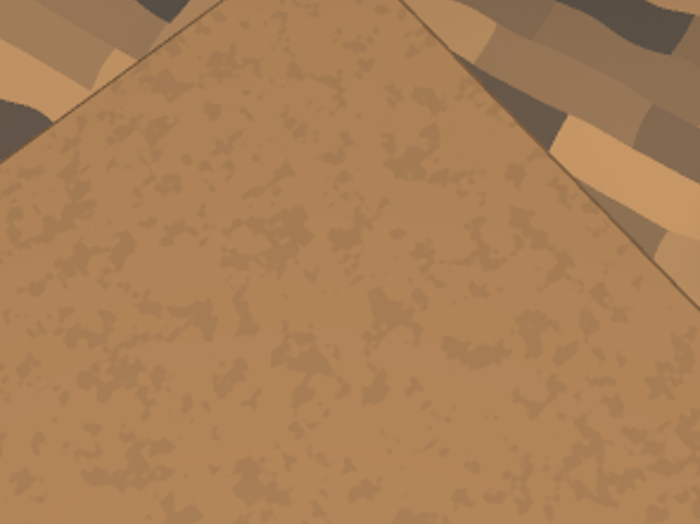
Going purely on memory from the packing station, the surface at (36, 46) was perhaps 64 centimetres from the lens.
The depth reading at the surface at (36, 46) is 25 centimetres.
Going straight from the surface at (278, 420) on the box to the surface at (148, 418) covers 1.7 centimetres.
